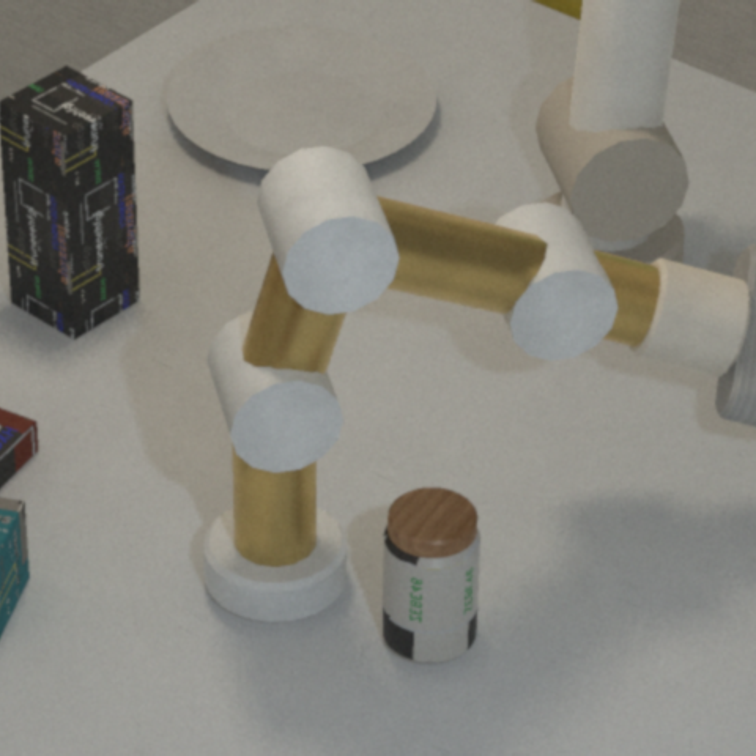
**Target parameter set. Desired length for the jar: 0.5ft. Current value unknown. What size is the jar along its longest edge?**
0.4ft

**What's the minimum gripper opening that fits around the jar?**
0.2ft

